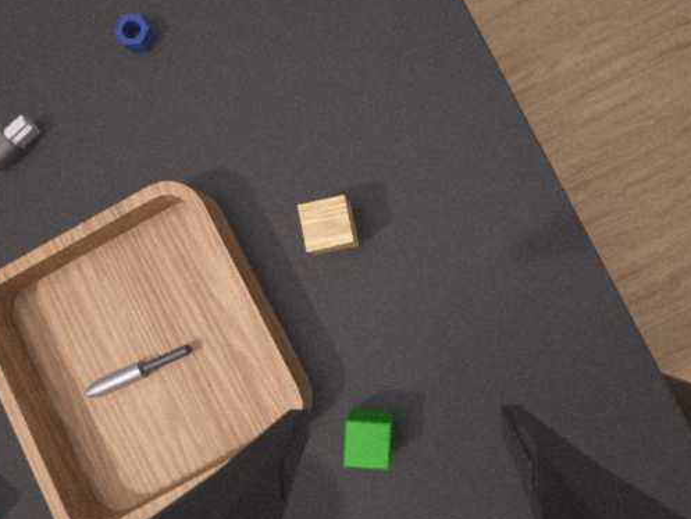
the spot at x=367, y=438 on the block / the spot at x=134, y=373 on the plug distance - 5.6 inches
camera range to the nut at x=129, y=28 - 11.9 inches
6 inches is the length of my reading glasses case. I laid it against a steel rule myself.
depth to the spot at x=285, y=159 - 11.3 inches
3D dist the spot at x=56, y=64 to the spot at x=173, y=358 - 8.1 inches
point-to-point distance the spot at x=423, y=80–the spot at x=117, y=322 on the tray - 9.4 inches
